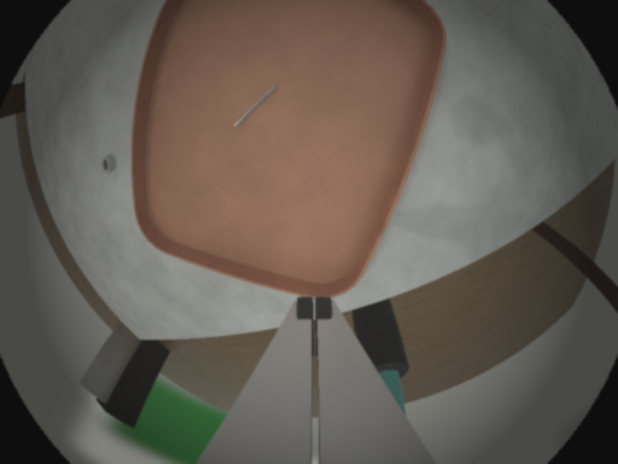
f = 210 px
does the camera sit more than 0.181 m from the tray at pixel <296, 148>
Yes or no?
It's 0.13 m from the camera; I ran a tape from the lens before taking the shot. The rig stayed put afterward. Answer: No.
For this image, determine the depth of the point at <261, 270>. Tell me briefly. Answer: That's 0.179 m.
